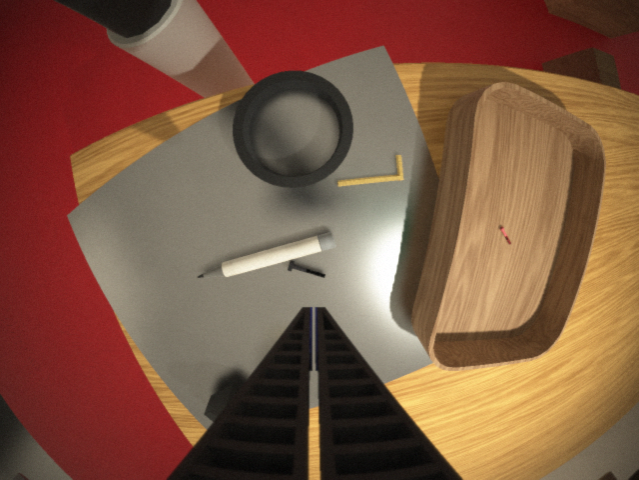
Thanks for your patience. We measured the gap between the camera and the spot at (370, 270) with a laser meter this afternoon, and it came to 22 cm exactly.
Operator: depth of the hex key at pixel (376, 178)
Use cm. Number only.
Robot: 19.8
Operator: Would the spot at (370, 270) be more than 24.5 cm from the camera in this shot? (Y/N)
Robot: N
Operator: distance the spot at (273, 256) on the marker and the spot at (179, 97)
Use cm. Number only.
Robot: 97.2
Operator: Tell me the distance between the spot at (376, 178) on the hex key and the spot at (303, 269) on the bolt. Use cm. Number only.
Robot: 8.6
